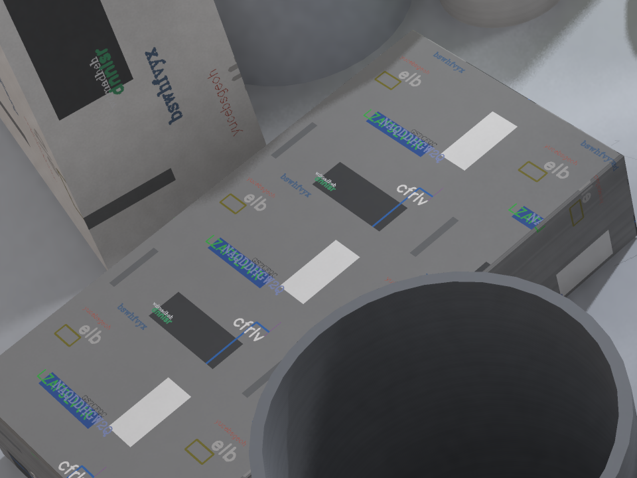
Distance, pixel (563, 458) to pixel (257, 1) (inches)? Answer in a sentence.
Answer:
A straight line from pixel (563, 458) to pixel (257, 1) would be 8.6 inches long.
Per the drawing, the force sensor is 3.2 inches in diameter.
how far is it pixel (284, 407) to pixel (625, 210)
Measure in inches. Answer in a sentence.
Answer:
In the real scene, pixel (284, 407) and pixel (625, 210) are separated by 6.9 inches, point to point.
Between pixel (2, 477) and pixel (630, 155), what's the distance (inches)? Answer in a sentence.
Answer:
The straight-line distance between pixel (2, 477) and pixel (630, 155) is 8.5 inches.
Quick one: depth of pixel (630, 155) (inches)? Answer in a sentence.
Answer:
The camera is separated from pixel (630, 155) by 24.6 inches.
